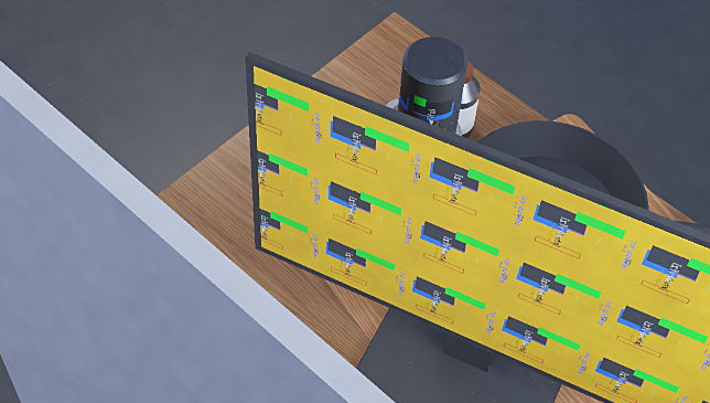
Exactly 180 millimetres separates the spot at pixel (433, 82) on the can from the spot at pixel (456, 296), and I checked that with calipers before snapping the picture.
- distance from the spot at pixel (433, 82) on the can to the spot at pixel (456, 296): 180 millimetres
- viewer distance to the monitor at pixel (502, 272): 948 millimetres
